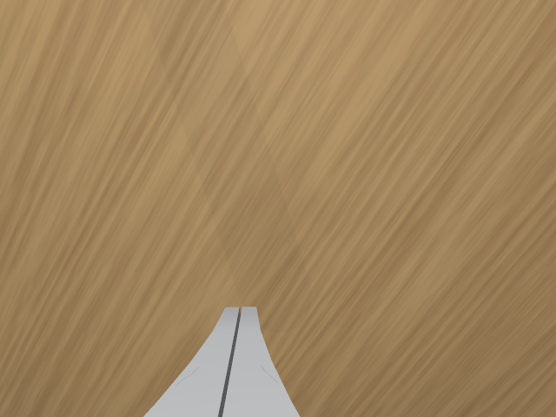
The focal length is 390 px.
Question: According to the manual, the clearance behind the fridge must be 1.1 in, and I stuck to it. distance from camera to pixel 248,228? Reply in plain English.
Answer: Approximately 12.7 in.

